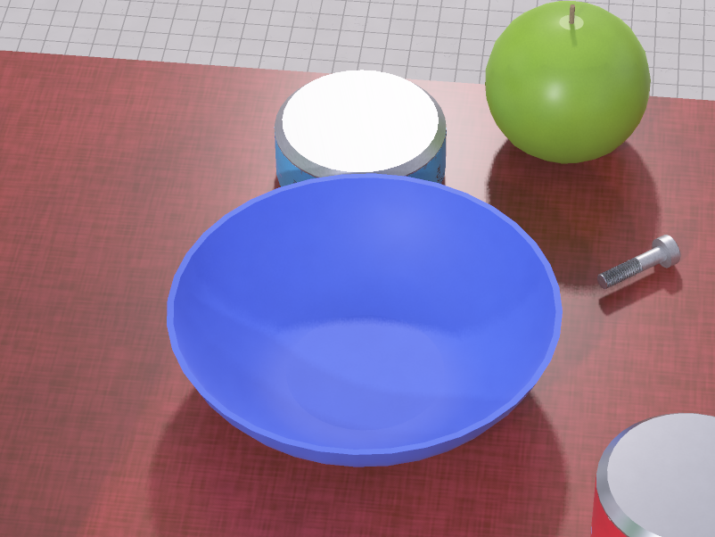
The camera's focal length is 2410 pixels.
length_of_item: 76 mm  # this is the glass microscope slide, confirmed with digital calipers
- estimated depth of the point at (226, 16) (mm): 2715
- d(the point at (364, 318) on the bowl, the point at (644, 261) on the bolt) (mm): 138
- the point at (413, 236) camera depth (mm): 1146
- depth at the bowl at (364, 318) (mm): 1135
